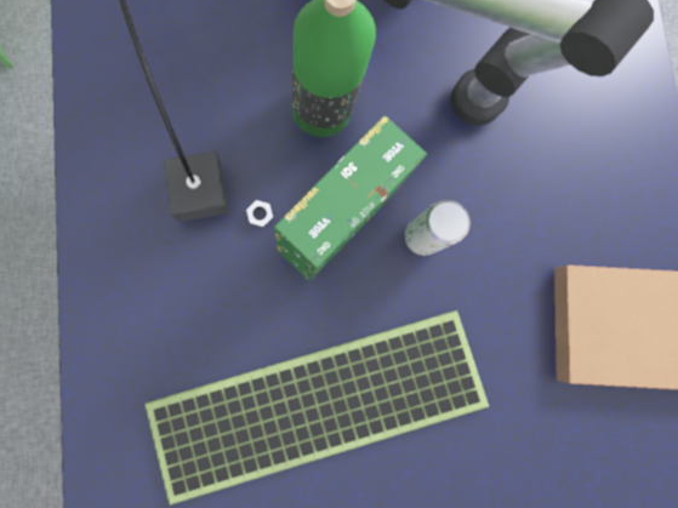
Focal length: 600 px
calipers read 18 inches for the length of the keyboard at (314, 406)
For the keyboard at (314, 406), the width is 5 inches.
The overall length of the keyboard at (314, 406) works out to 18 inches.
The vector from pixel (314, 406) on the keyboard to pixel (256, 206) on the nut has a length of 12 inches.
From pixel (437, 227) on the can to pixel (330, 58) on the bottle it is 10 inches.
